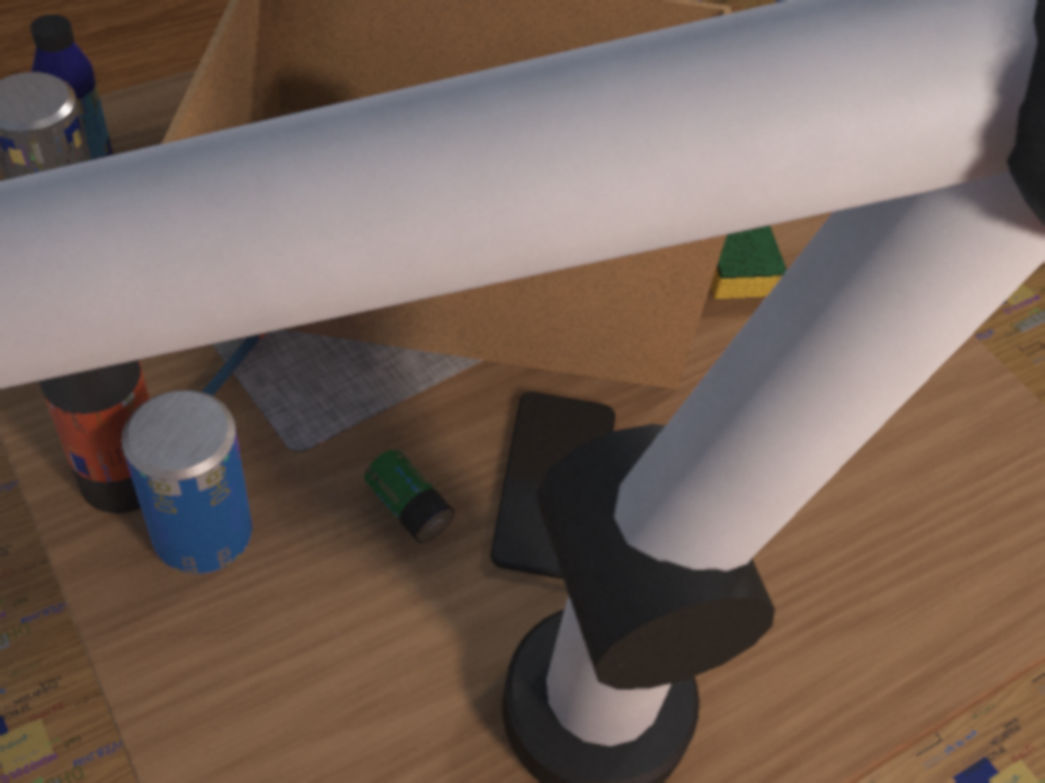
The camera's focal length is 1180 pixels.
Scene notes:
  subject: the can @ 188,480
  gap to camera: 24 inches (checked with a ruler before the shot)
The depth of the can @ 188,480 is 24 inches.
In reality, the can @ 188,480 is 2.2 inches wide.
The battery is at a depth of 27.7 inches.
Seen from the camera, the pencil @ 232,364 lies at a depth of 30.5 inches.
